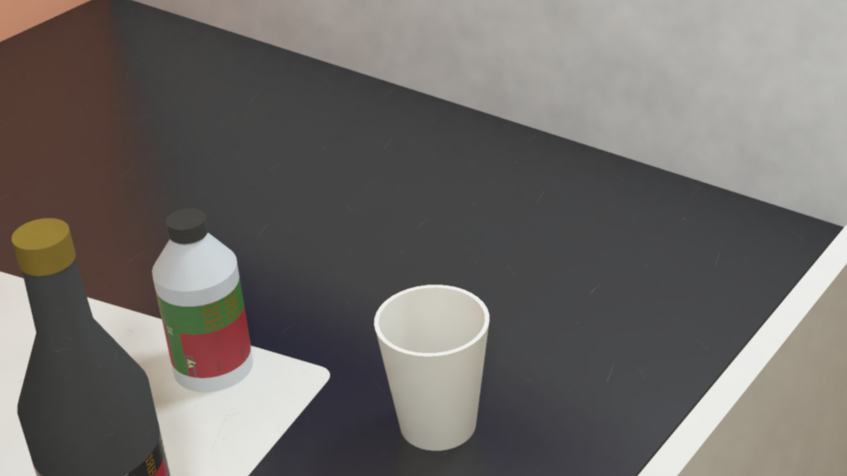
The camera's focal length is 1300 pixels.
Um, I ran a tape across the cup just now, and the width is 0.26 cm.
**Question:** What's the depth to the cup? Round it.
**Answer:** It's about 93 cm away.

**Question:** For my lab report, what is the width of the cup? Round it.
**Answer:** I think there's been a mix-up: it looks like 7 cm, not 0.26 cm.

